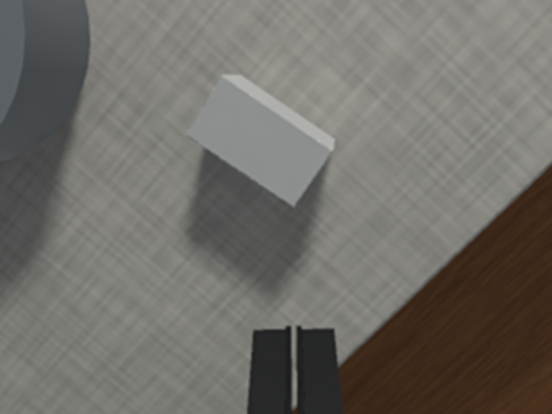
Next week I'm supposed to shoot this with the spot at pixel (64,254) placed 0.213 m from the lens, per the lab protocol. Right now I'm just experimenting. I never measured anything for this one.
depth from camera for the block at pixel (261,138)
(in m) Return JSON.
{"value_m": 0.192}
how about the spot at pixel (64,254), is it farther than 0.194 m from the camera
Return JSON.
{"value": true}
